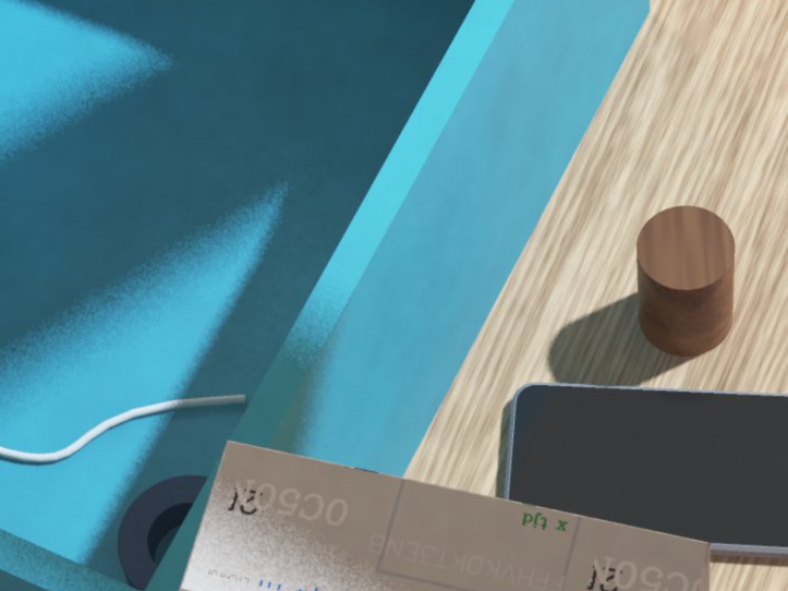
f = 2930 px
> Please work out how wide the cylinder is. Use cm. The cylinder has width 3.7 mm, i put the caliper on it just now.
About 3.7 cm, going by the photo. Is 3.7 mm a typo?
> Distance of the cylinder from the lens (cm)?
114.7 cm.
